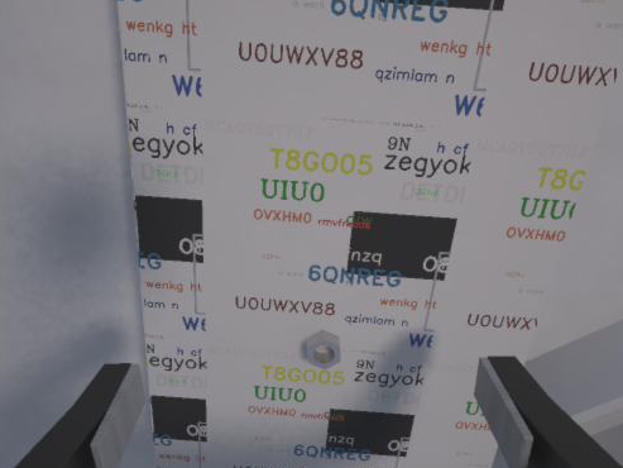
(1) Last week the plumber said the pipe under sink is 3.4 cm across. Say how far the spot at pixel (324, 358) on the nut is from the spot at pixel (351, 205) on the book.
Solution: Roughly 6.4 cm
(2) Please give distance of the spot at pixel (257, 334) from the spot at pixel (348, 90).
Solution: Roughly 9.9 cm
